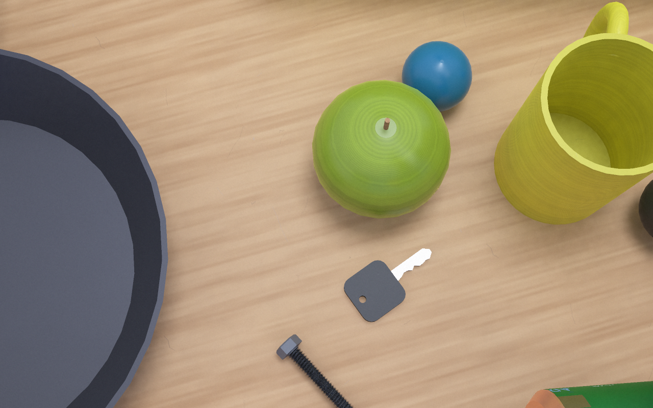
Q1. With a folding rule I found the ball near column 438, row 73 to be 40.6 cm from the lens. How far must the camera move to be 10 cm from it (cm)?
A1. 30.6 cm

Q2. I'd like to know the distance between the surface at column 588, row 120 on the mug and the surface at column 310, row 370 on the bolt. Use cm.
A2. 21.2 cm

